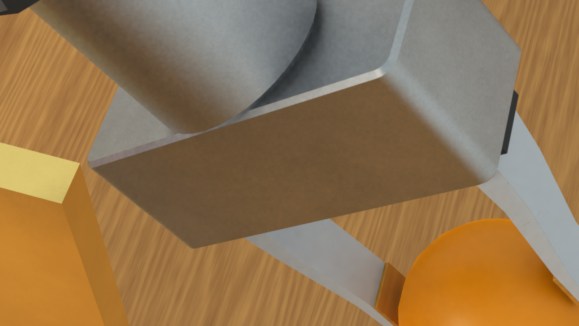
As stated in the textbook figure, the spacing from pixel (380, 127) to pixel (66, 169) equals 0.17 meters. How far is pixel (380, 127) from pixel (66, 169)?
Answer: 0.17 meters
